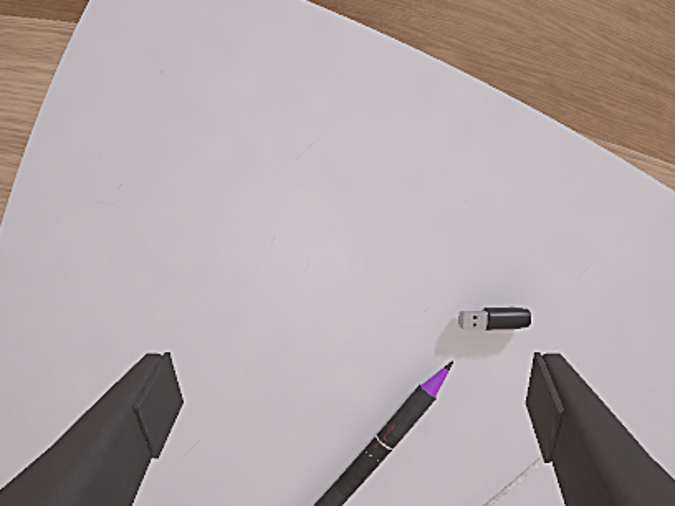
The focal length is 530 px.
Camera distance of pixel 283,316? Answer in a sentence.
The camera is 23.6 cm from pixel 283,316.
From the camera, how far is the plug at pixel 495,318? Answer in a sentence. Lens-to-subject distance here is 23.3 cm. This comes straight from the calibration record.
That's given as 23.3 cm.
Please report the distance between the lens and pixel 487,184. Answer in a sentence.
It's 23.7 cm away.
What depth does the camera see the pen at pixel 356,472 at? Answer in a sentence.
The depth is 23.7 cm.
